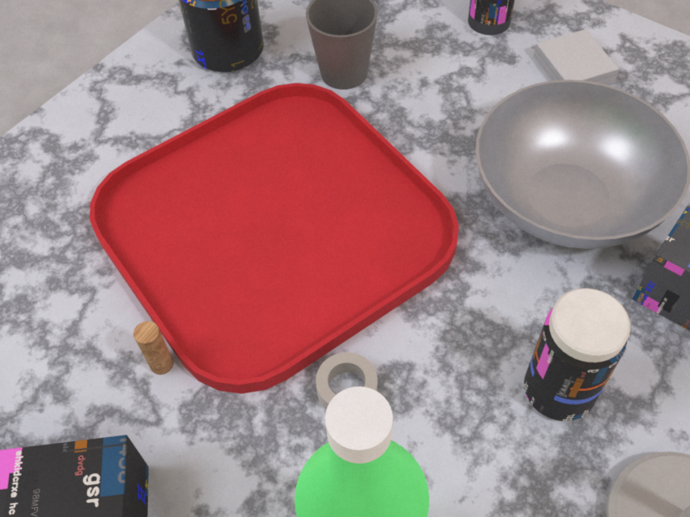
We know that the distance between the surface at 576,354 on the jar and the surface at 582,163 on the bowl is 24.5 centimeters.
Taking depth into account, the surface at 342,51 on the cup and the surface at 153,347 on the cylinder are 30 centimeters apart.
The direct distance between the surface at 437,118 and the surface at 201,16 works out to 22.1 centimeters.
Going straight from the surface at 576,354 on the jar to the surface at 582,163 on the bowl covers 24.5 centimeters.
